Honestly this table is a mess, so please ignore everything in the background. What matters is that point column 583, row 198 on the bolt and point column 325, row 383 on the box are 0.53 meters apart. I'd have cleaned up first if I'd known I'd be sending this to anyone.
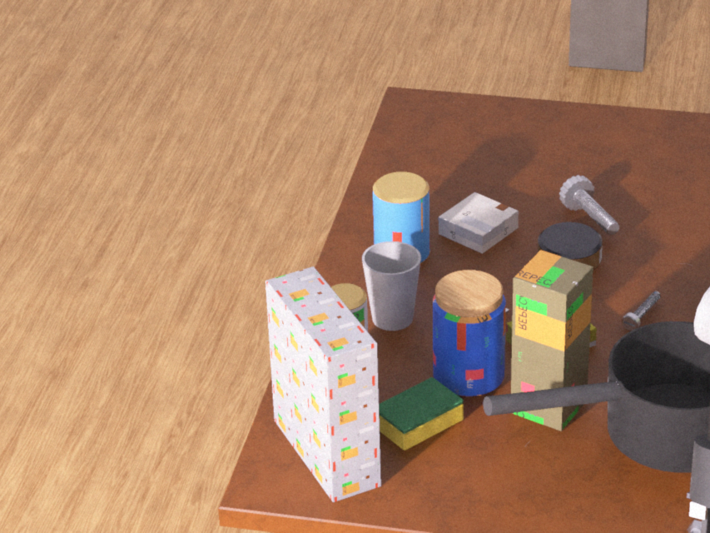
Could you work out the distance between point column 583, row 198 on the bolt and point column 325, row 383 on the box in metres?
0.53 meters
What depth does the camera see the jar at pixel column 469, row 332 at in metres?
About 1.92 meters
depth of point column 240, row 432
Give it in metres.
About 2.8 meters
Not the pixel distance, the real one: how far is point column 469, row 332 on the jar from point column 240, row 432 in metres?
About 0.94 meters
